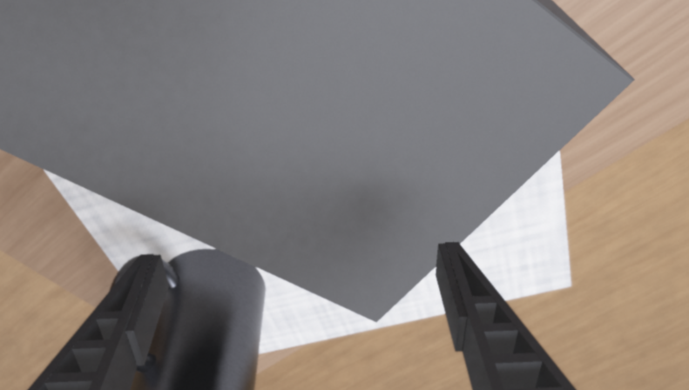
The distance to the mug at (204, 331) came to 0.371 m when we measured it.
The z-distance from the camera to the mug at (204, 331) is 0.371 m.
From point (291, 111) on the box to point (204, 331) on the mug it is 0.191 m.
